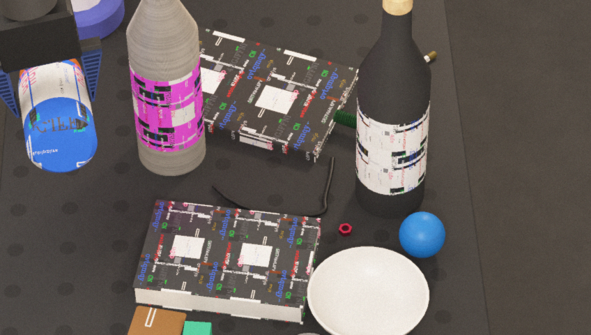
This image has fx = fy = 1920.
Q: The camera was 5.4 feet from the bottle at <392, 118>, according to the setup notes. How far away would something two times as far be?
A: 10.8 feet
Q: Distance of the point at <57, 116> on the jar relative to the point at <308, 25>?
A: 1.3 feet
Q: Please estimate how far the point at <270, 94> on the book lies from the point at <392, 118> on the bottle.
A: 0.7 feet
